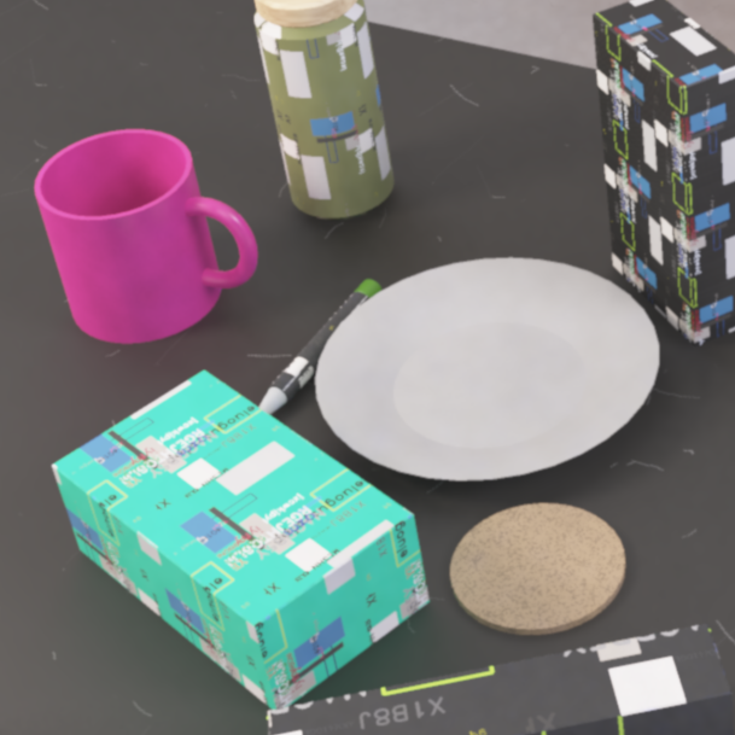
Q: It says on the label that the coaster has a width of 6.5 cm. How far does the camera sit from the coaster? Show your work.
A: Physical size ≈ 6.5 cm (your figure)
Endpoints: (450, 569), (624, 569)
Apparent size = 624 − 450 = 174 px
Focal length ≈ 2020 px
Depth = focal length × physical size ÷ apparent size = 2020 × 6.5 ÷ 174 = 75.5 cm
